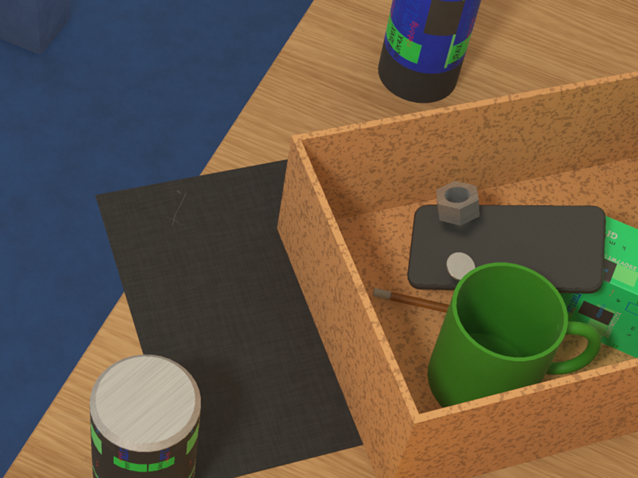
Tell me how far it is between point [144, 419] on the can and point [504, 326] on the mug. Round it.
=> They're about 32 centimetres apart.
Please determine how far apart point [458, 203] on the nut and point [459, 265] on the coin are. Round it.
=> Around 5 centimetres.
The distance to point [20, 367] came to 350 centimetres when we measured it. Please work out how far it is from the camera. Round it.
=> Based on your figure, 350 centimetres.
